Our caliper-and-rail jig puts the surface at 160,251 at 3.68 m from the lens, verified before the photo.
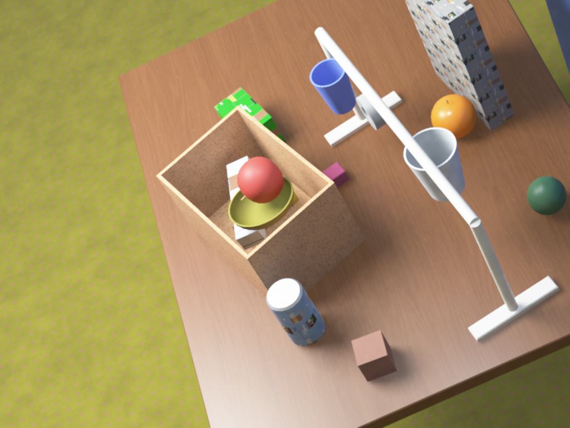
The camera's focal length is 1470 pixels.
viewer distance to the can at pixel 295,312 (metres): 2.48
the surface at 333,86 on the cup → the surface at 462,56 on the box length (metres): 0.24
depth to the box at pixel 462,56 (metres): 2.54
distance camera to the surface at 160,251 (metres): 3.68
